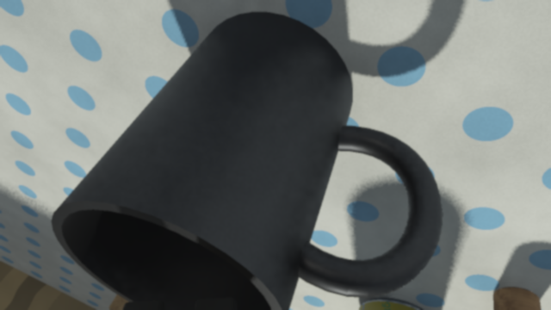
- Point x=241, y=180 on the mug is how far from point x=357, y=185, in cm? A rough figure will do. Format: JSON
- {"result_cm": 11}
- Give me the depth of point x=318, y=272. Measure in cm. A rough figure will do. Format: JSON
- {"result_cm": 11}
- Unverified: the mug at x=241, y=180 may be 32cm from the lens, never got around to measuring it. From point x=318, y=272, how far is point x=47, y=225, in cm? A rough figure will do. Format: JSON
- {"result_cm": 36}
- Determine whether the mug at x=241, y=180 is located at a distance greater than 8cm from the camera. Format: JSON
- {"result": true}
